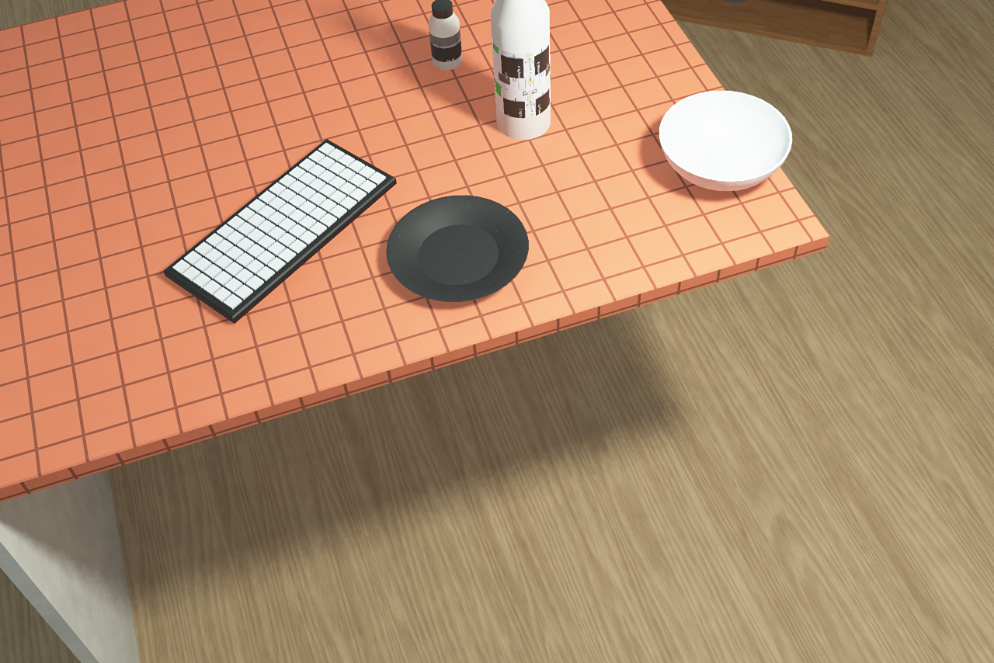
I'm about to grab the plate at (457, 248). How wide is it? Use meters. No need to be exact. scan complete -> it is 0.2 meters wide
0.2
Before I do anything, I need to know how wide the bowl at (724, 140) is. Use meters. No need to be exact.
0.2
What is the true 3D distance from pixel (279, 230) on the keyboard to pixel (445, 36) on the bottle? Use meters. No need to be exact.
0.4
